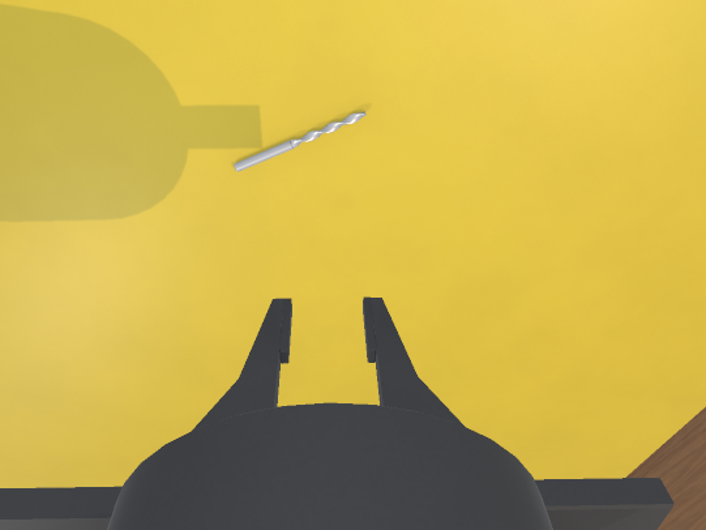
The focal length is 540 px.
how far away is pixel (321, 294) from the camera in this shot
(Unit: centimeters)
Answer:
30 centimetres
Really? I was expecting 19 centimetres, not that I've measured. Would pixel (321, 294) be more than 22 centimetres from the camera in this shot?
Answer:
yes
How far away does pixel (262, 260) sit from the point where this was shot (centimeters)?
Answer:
28 centimetres
